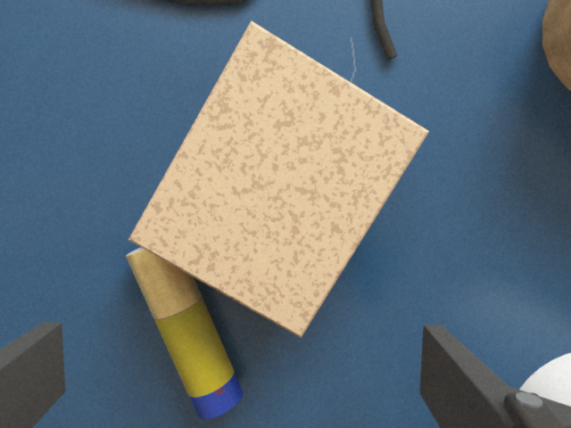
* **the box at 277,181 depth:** 12.3 centimeters
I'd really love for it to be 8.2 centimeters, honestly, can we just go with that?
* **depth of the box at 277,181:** 12.3 centimeters
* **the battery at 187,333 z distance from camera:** 15.1 centimeters
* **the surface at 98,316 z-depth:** 16.8 centimeters
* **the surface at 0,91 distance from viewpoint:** 15.8 centimeters
